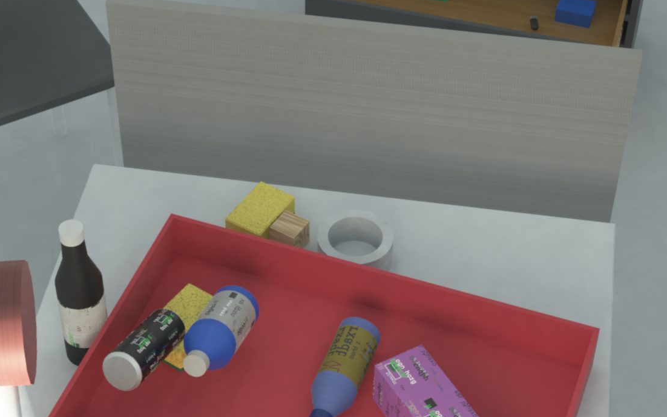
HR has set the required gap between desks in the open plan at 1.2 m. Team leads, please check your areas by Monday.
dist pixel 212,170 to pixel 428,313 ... 0.59 m
